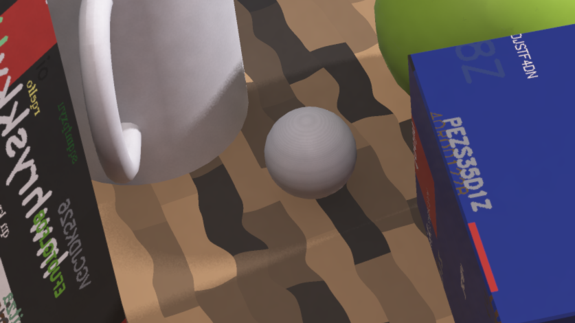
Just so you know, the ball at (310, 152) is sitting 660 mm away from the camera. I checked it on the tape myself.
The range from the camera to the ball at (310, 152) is 660 mm.
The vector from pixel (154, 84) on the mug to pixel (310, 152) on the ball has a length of 58 mm.
